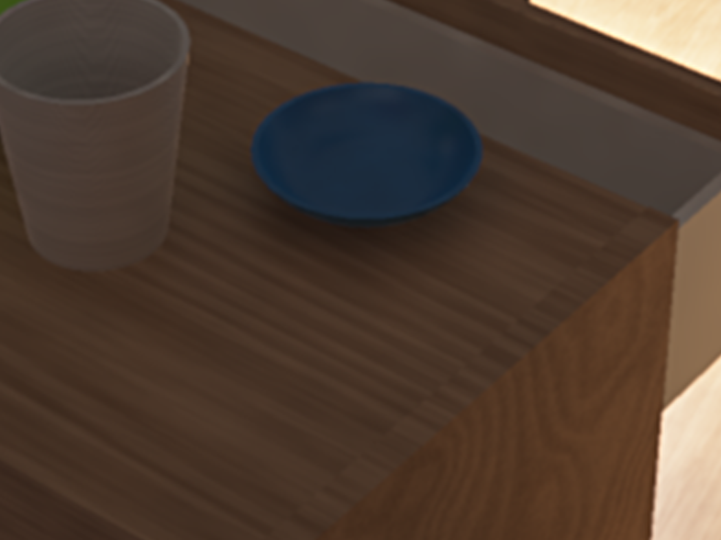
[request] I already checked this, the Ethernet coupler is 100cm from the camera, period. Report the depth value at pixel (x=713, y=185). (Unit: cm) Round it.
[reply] 136cm.
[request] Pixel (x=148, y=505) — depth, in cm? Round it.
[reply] 112cm.
